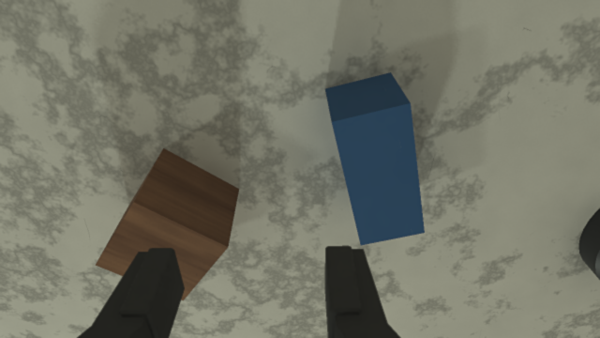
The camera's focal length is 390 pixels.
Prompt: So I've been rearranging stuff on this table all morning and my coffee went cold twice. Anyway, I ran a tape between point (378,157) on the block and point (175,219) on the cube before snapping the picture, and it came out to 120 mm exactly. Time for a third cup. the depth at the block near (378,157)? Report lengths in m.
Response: Around 0.214 metres.

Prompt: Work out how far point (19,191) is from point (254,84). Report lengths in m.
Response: Around 0.191 metres.

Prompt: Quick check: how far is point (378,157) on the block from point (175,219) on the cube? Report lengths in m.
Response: 0.12 metres.

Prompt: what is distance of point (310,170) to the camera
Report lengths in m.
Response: Around 0.274 metres.

